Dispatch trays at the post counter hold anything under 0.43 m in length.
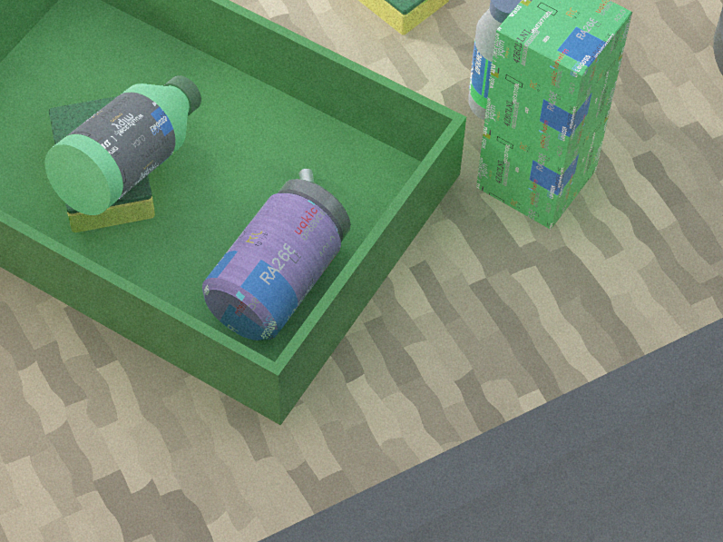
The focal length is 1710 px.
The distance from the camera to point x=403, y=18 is 1.405 m.
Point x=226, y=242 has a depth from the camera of 1.31 m.
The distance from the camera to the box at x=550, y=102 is 1.205 m.
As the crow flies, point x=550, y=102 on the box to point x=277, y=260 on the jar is 0.224 m.
